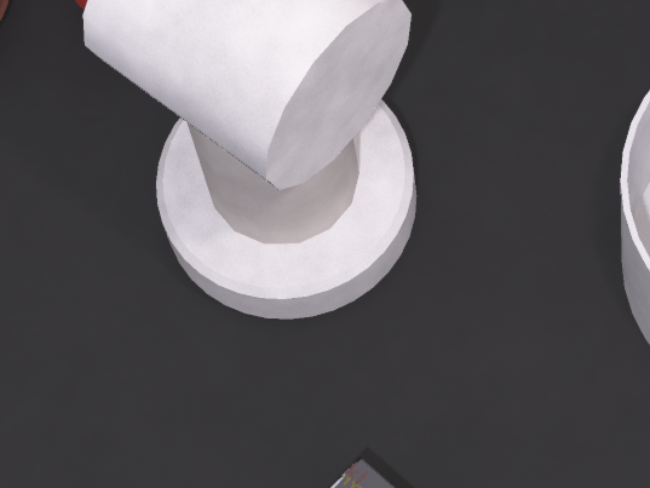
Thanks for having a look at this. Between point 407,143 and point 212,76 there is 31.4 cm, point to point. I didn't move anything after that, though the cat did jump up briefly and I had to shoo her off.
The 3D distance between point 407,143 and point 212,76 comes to 31.4 cm.
